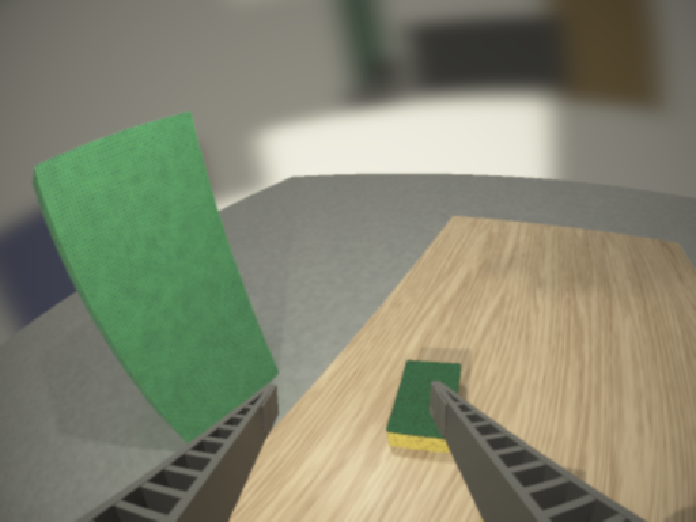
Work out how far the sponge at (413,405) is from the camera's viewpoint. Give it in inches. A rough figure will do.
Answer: 13 inches.
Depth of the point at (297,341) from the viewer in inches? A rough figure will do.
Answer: 72 inches.
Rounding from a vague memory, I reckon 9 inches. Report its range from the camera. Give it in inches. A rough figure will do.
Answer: 72 inches.
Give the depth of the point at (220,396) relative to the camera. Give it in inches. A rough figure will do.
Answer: 51 inches.
